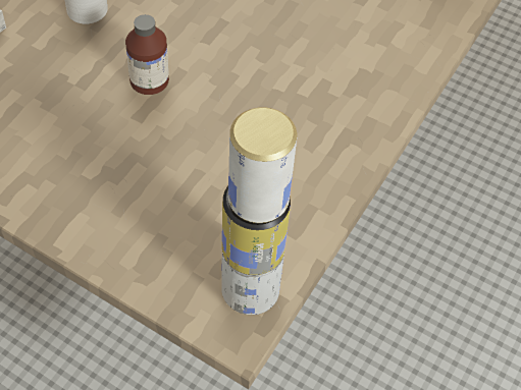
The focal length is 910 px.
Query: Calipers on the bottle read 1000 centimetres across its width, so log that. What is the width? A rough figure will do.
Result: That 1000 centimetres doesn't fit this picture. I'd estimate 6 centimetres.
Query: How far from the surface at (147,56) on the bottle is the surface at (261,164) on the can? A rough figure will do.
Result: 46 centimetres
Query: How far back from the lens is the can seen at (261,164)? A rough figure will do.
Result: 88 centimetres
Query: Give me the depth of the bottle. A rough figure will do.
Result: 129 centimetres
